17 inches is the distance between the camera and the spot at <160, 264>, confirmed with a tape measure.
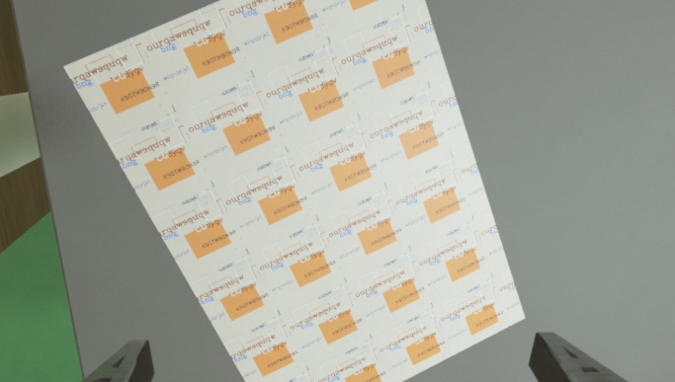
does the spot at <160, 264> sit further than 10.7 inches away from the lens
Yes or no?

Yes

